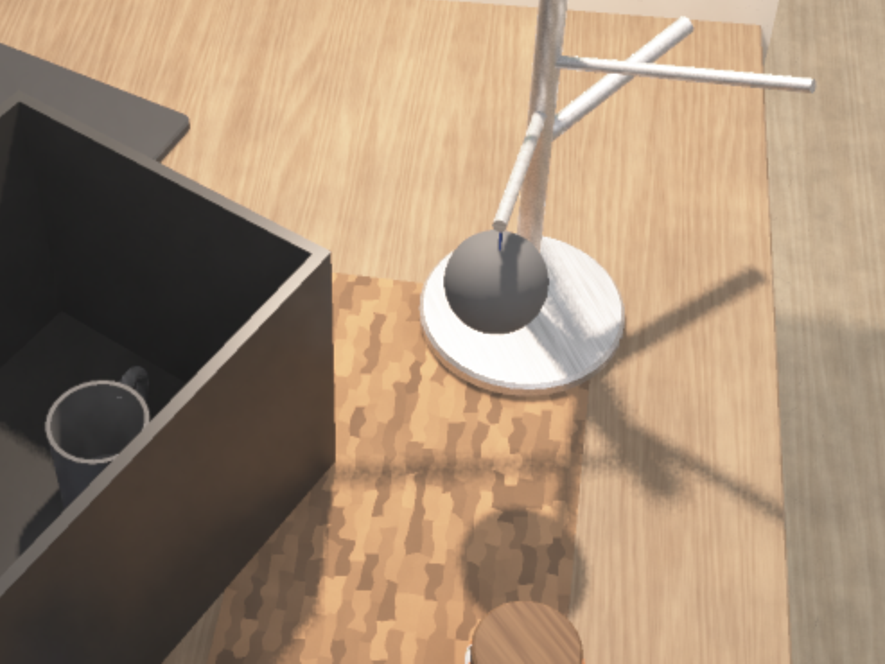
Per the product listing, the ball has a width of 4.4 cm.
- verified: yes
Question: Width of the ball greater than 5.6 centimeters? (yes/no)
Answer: no

